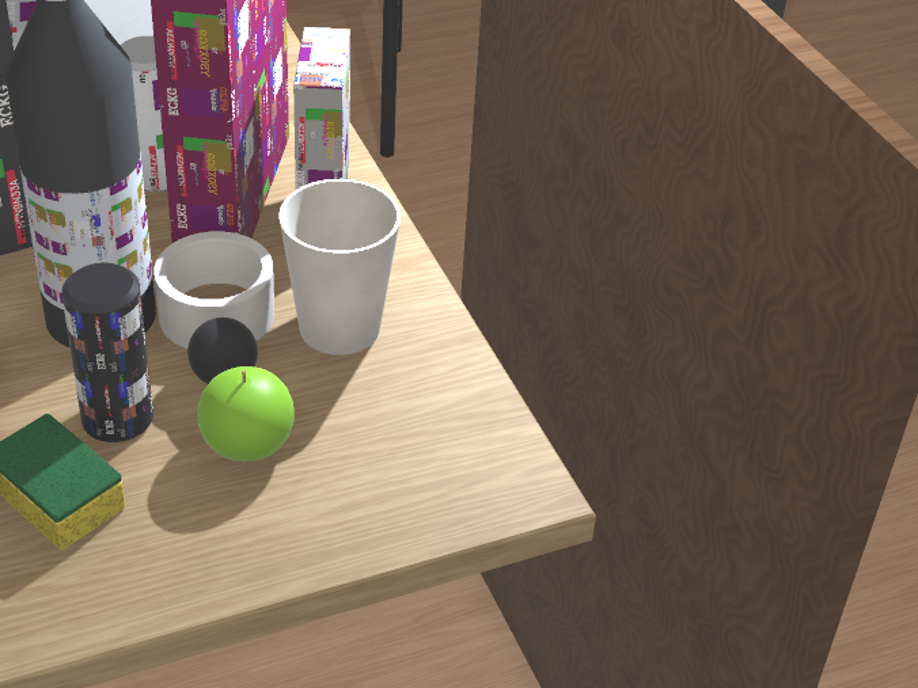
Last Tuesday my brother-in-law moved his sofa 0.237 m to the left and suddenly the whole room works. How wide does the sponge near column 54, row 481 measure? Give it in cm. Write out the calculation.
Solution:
Distance ≈ 104.7 cm
Edge pixels: (22, 514), (85, 445)
Apparent size = √((85 - 22)² + (514 - 445)²) = 93 px
Focal length ≈ 1510 px
Real size = distance · apparent size / focal length = 104.7 · 93 / 1510 = 6.4 cm
